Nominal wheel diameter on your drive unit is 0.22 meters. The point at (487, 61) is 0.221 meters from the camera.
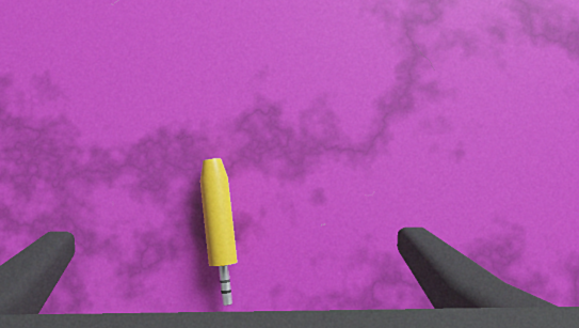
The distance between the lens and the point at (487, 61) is 0.221 meters.
